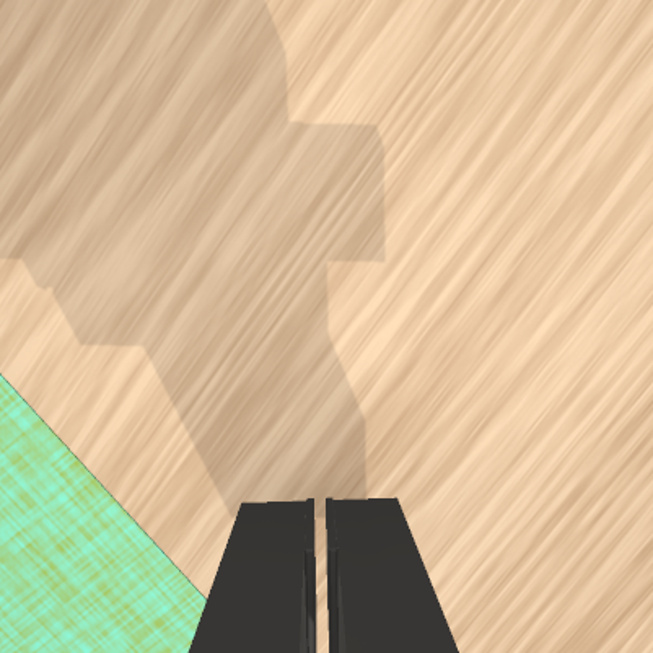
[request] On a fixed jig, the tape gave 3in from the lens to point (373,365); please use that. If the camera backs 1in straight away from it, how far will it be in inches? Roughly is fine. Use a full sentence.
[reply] It works out to 4in.
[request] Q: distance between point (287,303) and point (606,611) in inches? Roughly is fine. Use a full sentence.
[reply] A string stretched from point (287,303) to point (606,611) would measure 3in.
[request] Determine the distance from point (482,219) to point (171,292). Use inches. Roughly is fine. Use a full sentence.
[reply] The segment joining point (482,219) and point (171,292) has a length of 2in.
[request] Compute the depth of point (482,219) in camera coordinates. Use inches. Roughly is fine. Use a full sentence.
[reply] The z-distance from the camera to point (482,219) is 3in.
